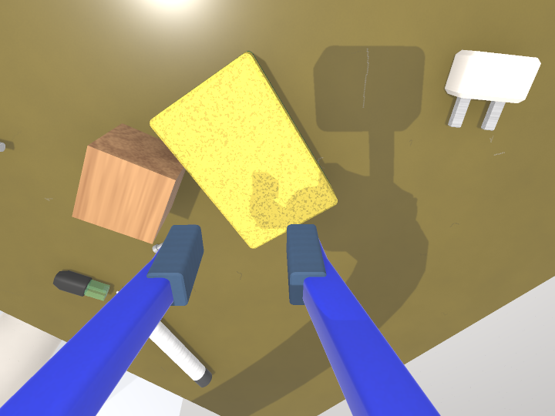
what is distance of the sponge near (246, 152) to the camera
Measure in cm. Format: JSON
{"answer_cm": 18.6}
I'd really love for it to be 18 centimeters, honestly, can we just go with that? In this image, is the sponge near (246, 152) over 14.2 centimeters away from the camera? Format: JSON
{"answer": true}
